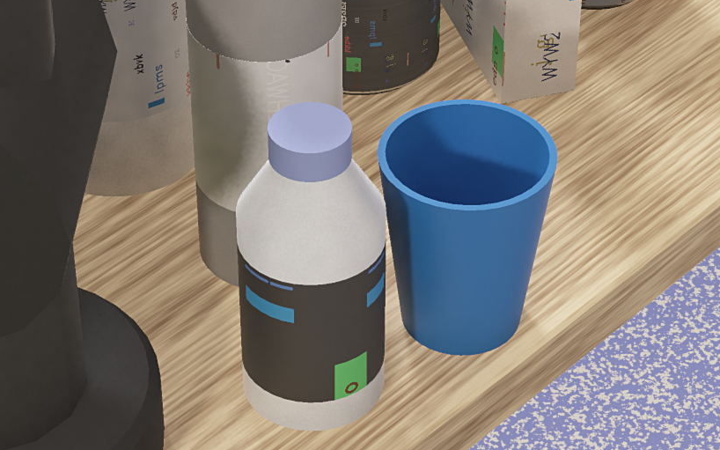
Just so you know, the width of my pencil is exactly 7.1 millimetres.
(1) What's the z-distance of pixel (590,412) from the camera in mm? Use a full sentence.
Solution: Relative to the camera, pixel (590,412) sits at a depth of 2167 millimetres.
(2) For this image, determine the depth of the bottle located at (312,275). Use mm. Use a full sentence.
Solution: The camera is separated from the bottle located at (312,275) by 800 millimetres.
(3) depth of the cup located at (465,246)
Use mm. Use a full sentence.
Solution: The range from the camera to the cup located at (465,246) is 836 millimetres.
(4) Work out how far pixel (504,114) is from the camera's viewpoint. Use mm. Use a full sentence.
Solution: Pixel (504,114) has a depth from the camera of 870 millimetres.
